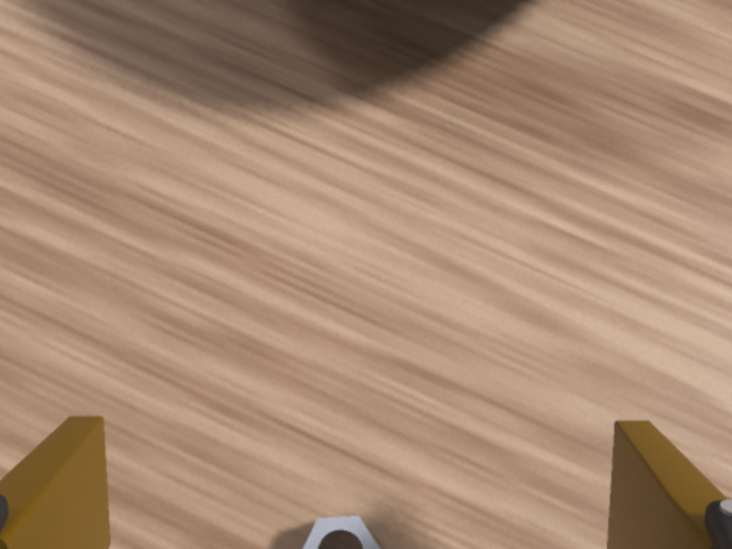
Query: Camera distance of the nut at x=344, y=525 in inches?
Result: roughly 7 inches
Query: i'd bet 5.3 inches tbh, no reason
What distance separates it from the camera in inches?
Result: roughly 7 inches
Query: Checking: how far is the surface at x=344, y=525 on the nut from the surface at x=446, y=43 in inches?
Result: roughly 4 inches
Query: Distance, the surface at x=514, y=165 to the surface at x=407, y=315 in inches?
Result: roughly 1.5 inches
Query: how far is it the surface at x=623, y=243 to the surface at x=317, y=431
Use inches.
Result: roughly 2.8 inches
